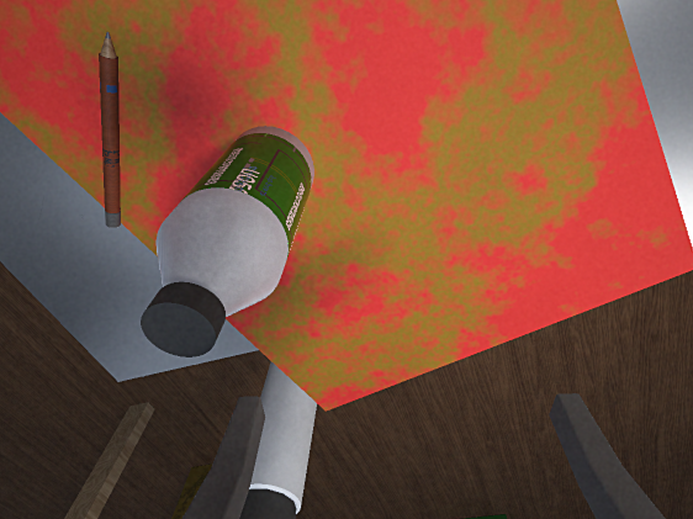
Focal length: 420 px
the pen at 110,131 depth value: 11.4 inches
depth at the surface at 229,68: 10.6 inches
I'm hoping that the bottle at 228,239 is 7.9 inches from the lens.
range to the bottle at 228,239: 7.5 inches
